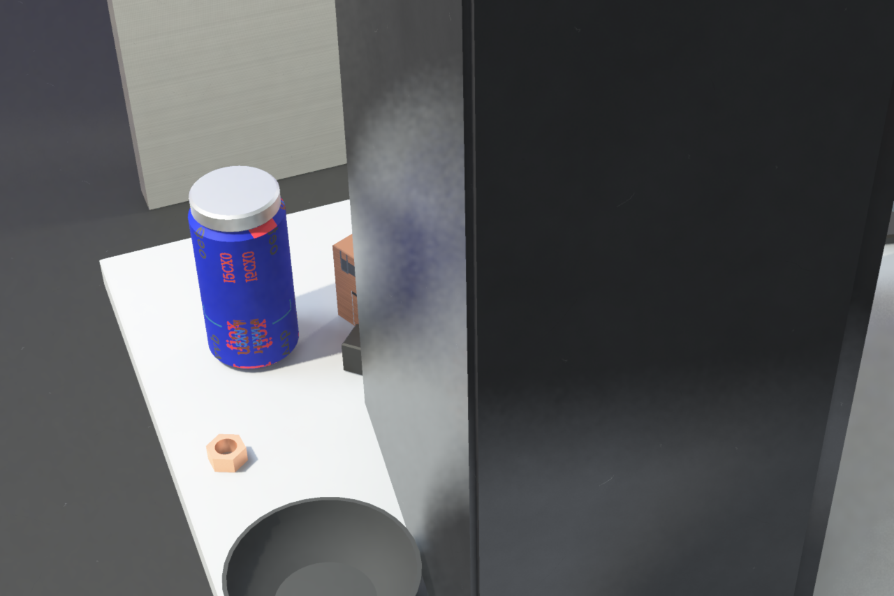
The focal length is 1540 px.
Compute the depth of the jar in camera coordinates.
1125 mm.
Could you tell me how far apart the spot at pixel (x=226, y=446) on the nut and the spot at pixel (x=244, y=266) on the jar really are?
132 mm.
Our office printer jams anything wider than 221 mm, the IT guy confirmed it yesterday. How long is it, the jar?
158 mm.
